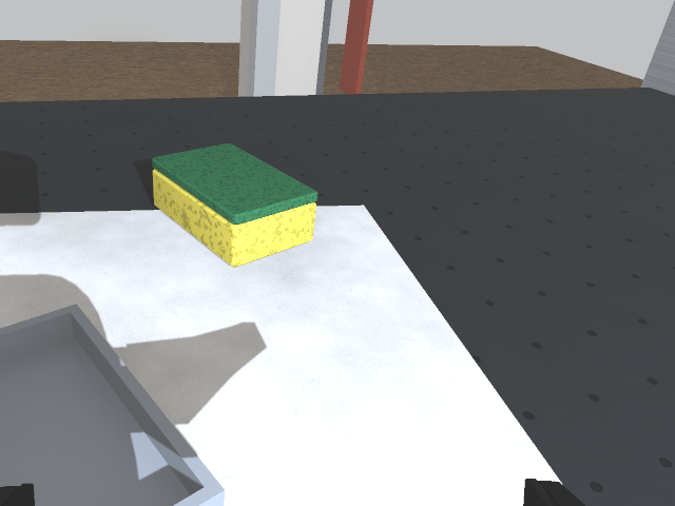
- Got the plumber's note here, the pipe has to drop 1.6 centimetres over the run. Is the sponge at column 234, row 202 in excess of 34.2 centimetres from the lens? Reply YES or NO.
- NO
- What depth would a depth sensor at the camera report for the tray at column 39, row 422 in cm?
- 18.9 centimetres
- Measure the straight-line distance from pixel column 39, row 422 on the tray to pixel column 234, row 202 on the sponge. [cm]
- 13.7 centimetres
